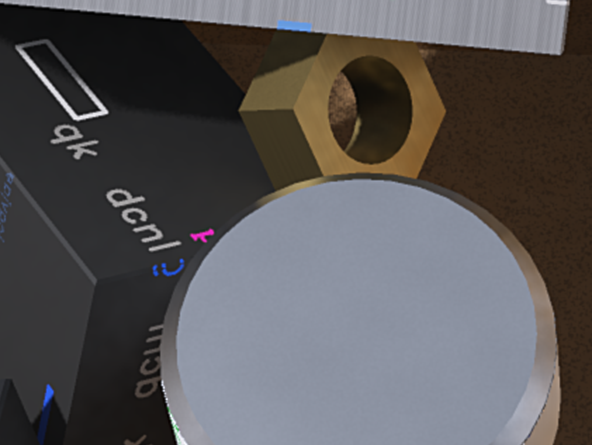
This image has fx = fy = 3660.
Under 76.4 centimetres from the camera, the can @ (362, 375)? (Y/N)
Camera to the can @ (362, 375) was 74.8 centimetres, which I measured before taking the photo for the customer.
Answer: Y
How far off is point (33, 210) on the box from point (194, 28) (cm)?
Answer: 18.7
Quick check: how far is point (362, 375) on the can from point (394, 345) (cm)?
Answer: 0.9
